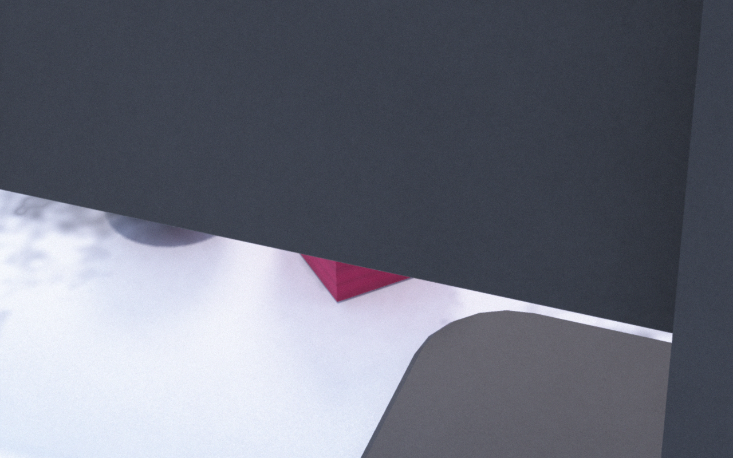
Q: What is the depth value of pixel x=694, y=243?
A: about 37cm
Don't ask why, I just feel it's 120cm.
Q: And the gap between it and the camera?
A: about 37cm
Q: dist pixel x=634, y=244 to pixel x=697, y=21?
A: about 5cm
